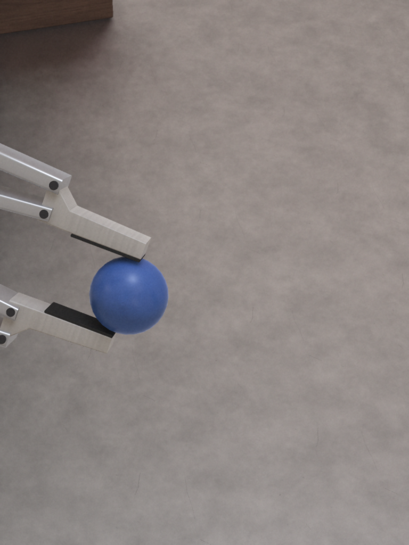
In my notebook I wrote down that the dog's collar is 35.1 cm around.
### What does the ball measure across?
3.9 cm or so.

